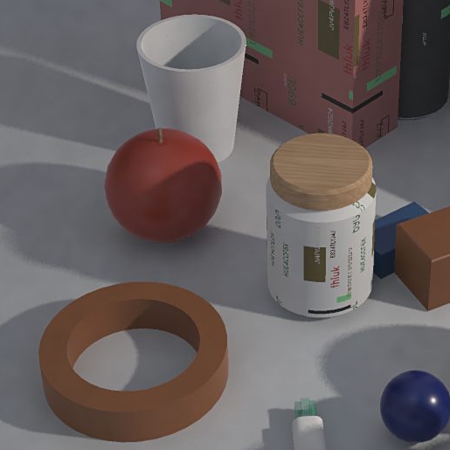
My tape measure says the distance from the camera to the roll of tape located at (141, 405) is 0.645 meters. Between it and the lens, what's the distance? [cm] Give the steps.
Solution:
Distance from the camera ≈ 64.5 cm (given)
So the depth is 64.5 cm.
